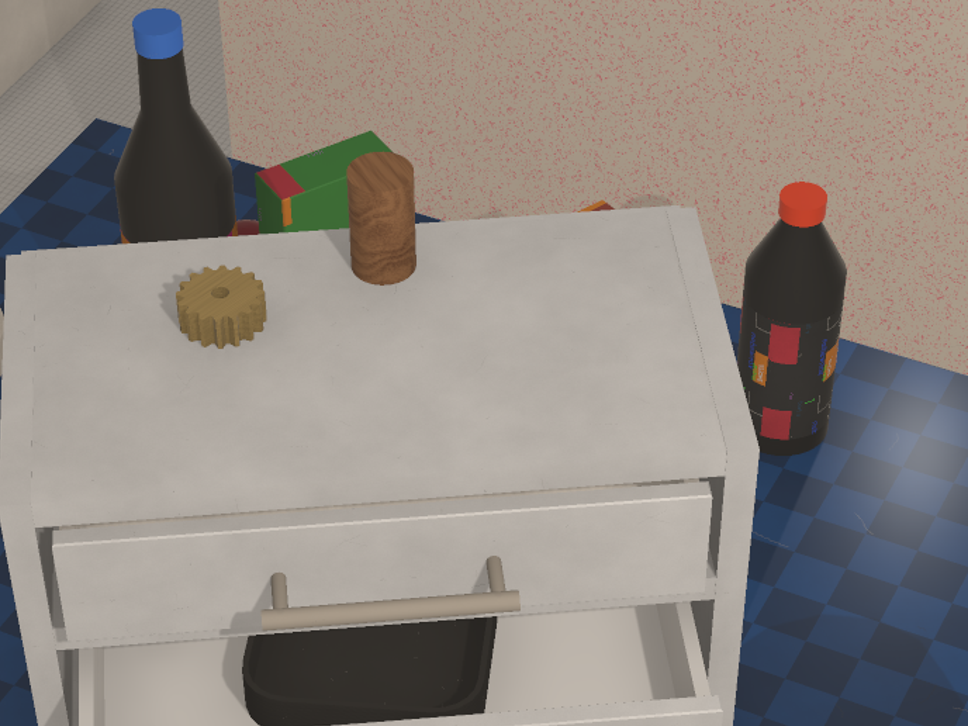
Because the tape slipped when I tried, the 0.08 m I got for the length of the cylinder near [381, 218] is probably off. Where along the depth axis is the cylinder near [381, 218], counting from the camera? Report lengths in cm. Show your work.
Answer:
True span ≈ 7.2 cm
Edge pixels: (379, 152), (385, 284)
Apparent span = √((385 − 379)² + (284 − 152)²) = 132 px
Focal length ≈ 2630 px
Distance from the camera = focal length × true span / apparent span = 2630 × 7.2 / 132 = 143.5 cm
